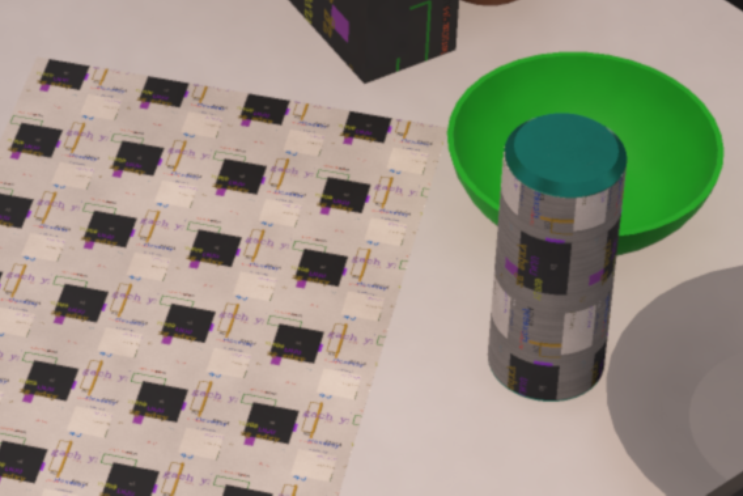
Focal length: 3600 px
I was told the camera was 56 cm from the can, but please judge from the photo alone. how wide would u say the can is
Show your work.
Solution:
Depth ≈ 157.5 cm
Endpoints: (495, 250), (615, 263)
Size in the image = √((615 - 495)² + (263 - 250)²) = 121 px
Actual size = depth × size in the image / focal length = 157.5 × 121 / 3600 = 5.3 cm
